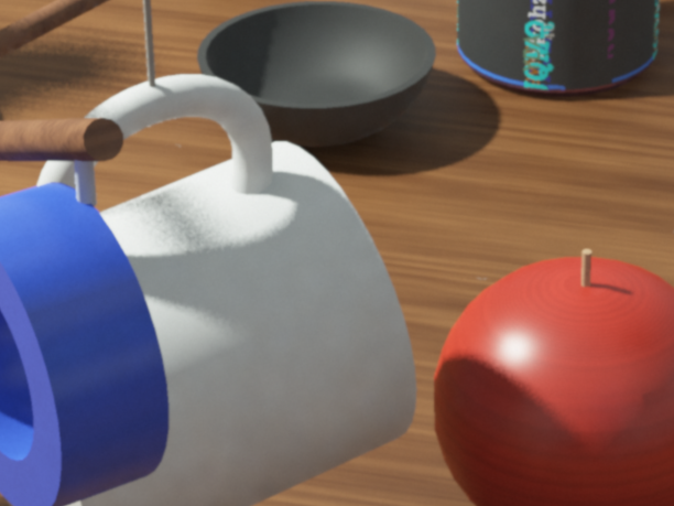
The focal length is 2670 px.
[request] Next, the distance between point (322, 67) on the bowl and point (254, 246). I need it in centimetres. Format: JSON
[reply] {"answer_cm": 33.1}
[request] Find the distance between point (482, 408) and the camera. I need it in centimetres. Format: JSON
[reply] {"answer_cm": 69.8}
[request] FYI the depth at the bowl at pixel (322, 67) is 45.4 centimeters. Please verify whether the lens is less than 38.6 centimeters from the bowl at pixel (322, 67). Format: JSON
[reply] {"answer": false}
